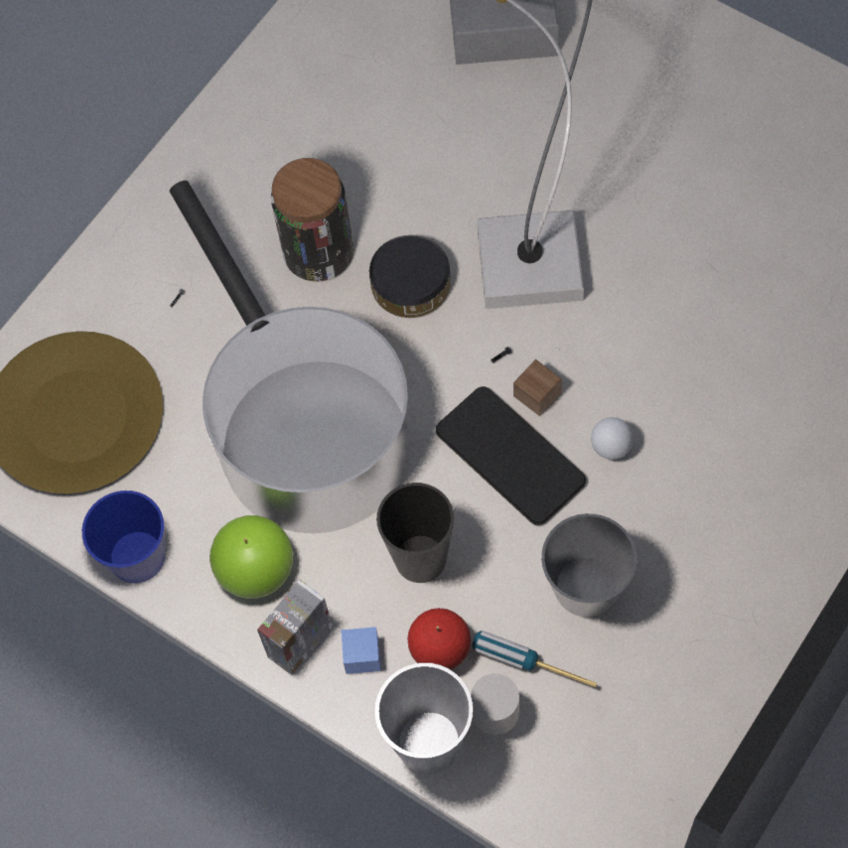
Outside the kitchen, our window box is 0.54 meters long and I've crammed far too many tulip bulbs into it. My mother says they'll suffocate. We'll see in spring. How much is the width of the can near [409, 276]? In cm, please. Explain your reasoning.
Depth ≈ 203.0 cm
Endpoints: (369, 276), (450, 276)
Size in pixels = 450 − 369 = 81 px
Focal length ≈ 1940 px
Actual size = depth × size in pixels / focal length = 203.0 × 81 / 1940 = 8.5 cm
